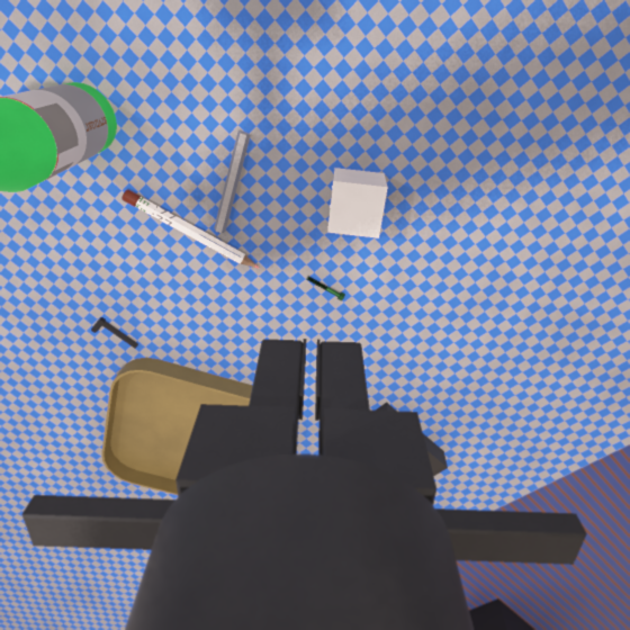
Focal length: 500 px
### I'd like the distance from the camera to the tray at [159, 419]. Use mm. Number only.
469

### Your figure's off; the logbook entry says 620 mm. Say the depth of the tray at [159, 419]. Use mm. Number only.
620

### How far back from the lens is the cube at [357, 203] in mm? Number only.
429

